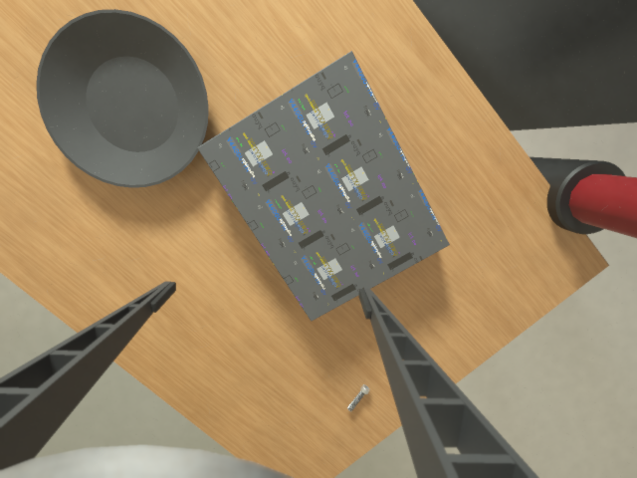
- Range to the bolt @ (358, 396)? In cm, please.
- 50.5 cm
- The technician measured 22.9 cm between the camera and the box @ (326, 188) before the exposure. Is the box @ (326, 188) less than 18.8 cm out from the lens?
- no
